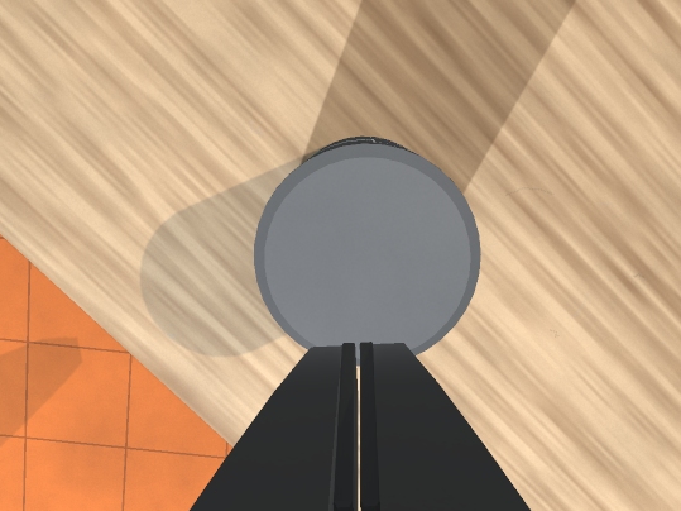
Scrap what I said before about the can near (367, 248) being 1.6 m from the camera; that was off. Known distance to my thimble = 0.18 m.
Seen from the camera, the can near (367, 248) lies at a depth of 0.211 m.
